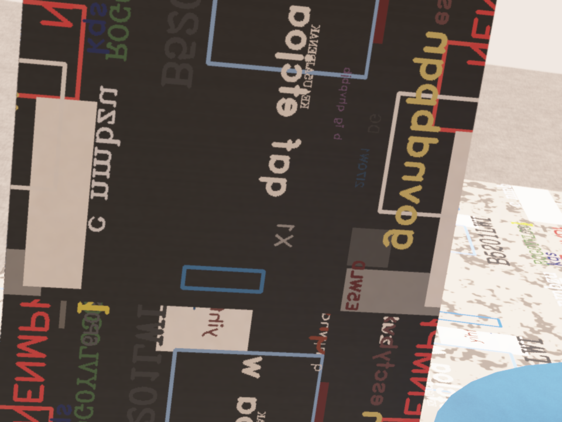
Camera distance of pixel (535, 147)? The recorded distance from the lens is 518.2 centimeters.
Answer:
518.2 centimeters
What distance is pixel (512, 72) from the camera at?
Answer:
roughly 656.9 centimeters
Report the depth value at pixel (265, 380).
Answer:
roughly 72.3 centimeters
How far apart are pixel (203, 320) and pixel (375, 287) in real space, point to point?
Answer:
roughly 9.6 centimeters
